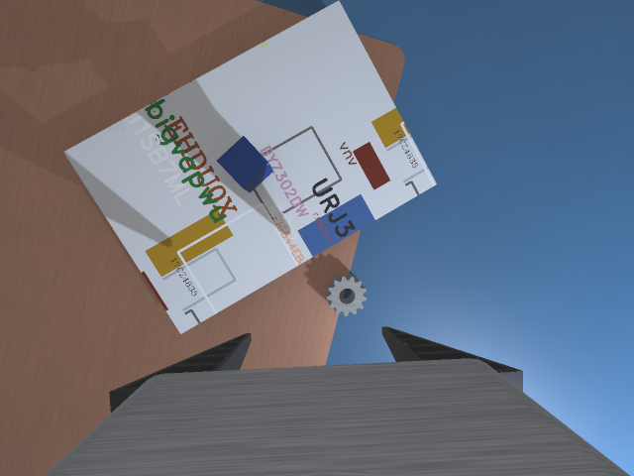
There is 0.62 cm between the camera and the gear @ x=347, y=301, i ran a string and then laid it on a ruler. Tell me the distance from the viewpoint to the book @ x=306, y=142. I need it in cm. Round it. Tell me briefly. About 17 cm from the camera.
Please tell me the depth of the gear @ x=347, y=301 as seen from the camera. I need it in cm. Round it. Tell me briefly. That 0.62 cm doesn't fit this picture. I'd estimate 19 cm.
